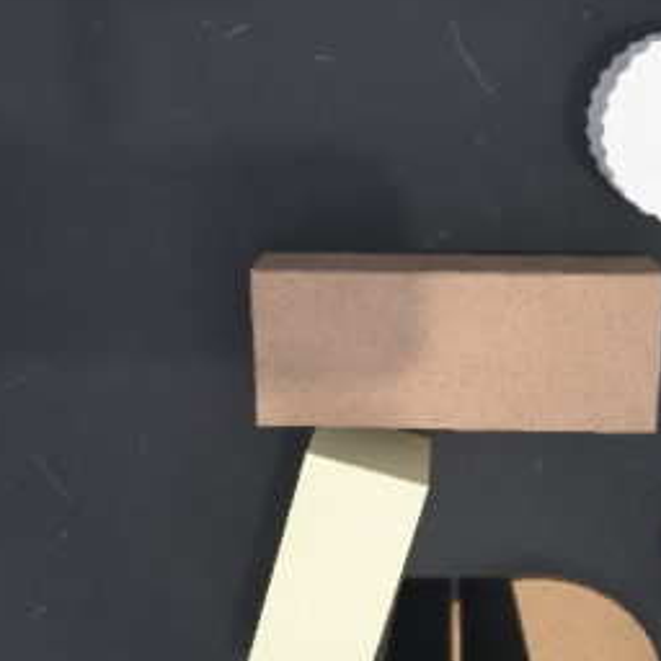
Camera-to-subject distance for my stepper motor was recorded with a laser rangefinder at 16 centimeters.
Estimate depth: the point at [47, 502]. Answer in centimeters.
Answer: The depth of the point at [47, 502] is 33 centimeters.
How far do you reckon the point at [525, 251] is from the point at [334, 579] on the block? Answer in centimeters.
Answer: Measured in 3D, the distance from the point at [334, 579] on the block to the point at [525, 251] is 11.8 centimeters.
